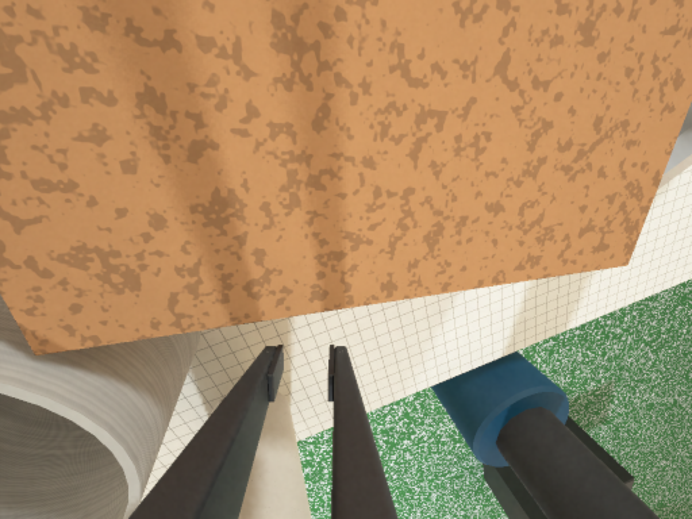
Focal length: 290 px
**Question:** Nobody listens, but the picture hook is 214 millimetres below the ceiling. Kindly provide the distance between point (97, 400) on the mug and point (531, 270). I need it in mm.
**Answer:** 137

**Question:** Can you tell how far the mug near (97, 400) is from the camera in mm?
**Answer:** 78

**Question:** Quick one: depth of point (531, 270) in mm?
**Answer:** 99

